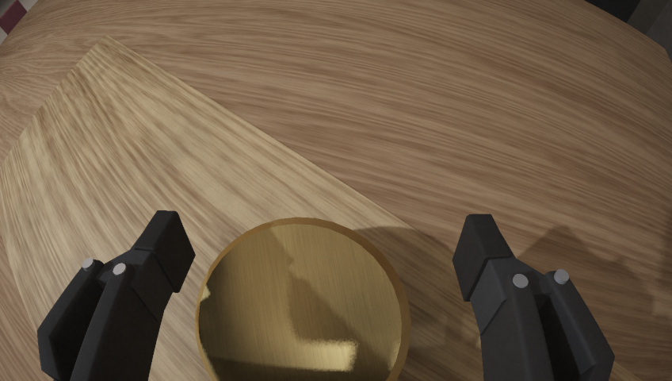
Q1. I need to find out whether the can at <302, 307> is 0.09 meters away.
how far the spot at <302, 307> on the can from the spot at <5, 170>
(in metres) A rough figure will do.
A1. Roughly 0.36 meters

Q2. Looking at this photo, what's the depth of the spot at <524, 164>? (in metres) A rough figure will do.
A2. Roughly 0.16 meters

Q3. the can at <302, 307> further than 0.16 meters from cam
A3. No

